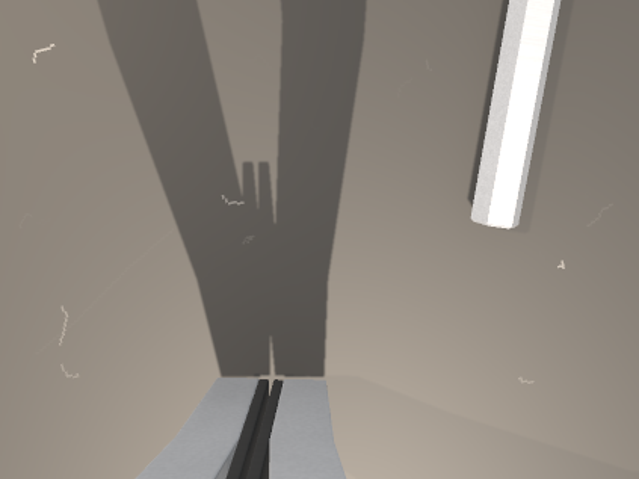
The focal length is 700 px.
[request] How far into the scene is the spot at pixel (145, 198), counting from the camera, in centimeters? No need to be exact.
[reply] 14cm
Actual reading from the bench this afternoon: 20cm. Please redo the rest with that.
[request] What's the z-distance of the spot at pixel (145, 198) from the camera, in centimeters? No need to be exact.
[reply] 20cm
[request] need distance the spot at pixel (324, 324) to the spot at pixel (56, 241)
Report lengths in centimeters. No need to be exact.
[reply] 8cm
